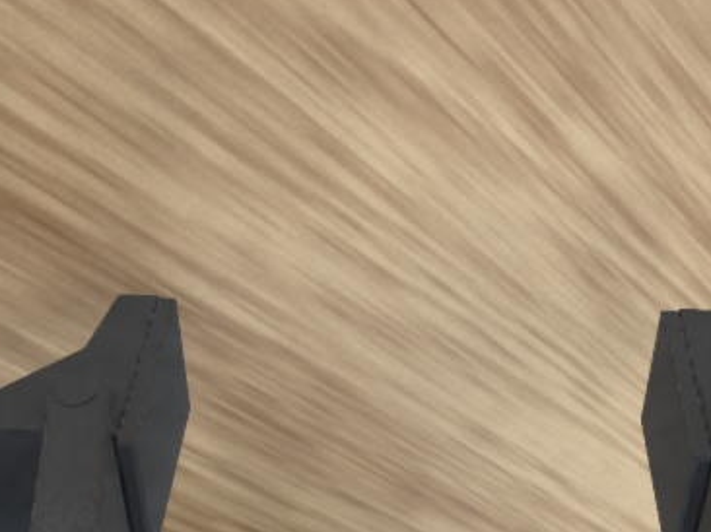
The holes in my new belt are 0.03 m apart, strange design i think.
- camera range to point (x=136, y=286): 0.174 m
